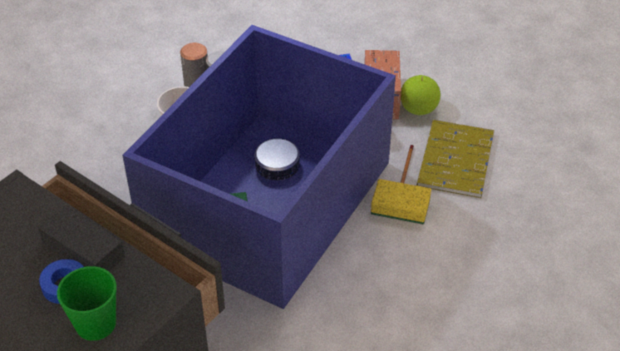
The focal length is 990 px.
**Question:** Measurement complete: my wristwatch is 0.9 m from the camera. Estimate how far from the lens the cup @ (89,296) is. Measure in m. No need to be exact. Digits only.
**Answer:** 1.3

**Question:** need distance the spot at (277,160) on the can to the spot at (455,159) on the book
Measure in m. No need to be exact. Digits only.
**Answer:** 0.3

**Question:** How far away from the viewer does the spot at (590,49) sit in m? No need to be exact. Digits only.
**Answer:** 2.2

